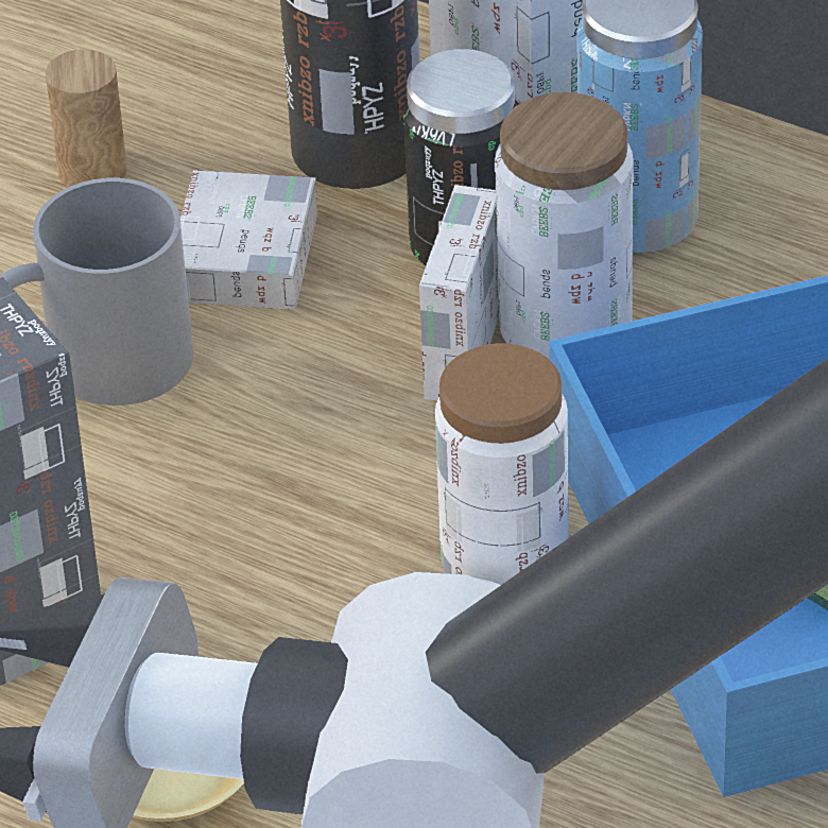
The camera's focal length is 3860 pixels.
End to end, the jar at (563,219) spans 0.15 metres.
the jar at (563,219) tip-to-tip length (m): 0.15
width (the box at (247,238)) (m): 0.08
